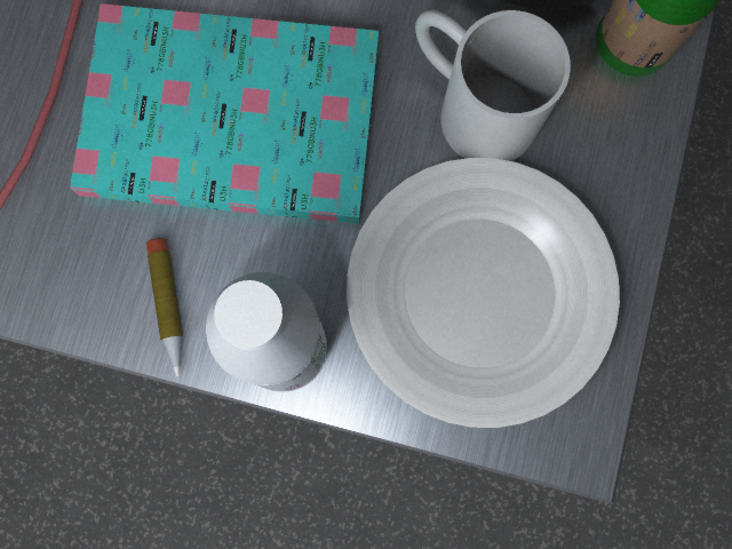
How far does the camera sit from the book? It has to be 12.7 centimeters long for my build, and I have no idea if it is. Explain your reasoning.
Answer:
True size ≈ 18.7 cm
Endpoints: (84, 99), (369, 127)
Apparent size = sqrt((369 - 84)^2 + (127 - 99)^2) = 286 px
Focal length ≈ 840 px
Depth = focal length * true size / apparent size = 840 * 18.7 / 286 = 54.9 cm
